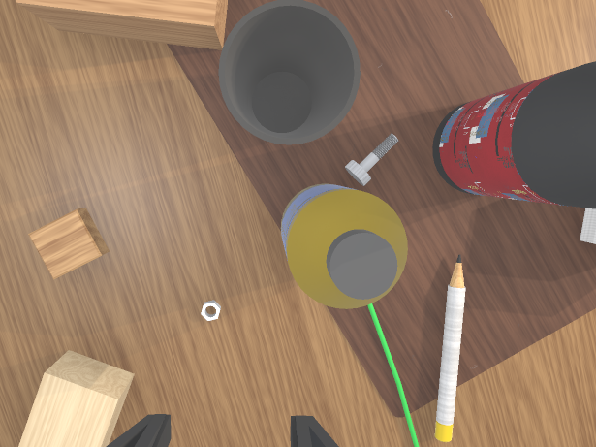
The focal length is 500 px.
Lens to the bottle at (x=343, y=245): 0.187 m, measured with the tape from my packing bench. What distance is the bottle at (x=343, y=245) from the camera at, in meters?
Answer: 0.187
